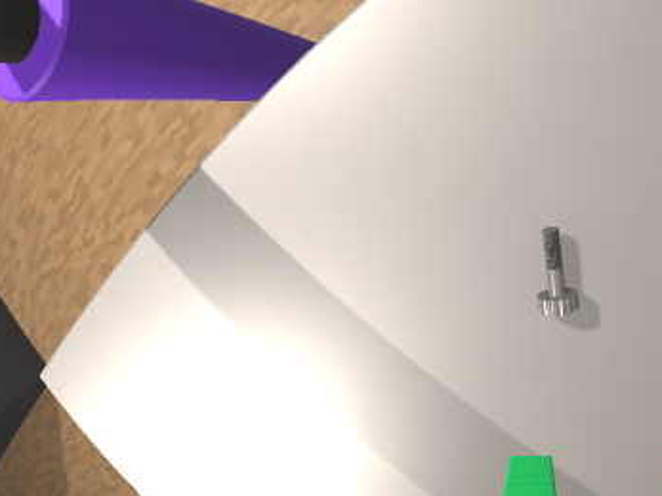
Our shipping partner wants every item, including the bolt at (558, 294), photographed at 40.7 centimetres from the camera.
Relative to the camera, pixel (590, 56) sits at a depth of 21.2 centimetres.
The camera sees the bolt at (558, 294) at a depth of 22.9 centimetres.
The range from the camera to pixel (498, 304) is 25.2 centimetres.
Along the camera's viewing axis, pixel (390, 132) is 24.9 centimetres out.
